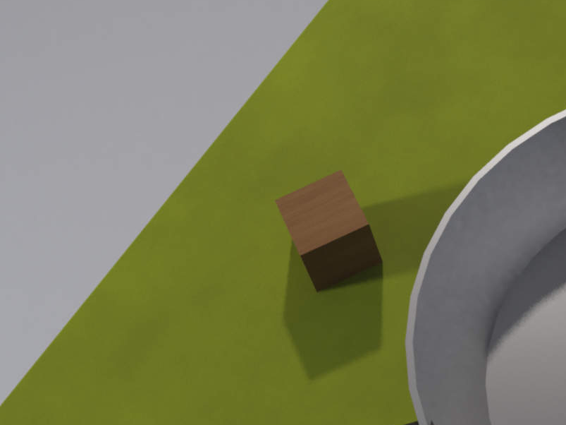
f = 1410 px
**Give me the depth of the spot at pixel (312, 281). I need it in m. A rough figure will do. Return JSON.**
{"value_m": 0.63}

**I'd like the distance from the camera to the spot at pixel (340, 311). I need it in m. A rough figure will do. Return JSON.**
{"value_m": 0.63}

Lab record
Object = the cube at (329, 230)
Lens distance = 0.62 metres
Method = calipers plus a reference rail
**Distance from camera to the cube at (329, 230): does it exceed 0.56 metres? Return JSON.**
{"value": true}

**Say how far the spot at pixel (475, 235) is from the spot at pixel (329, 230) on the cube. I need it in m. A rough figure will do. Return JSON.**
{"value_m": 0.06}

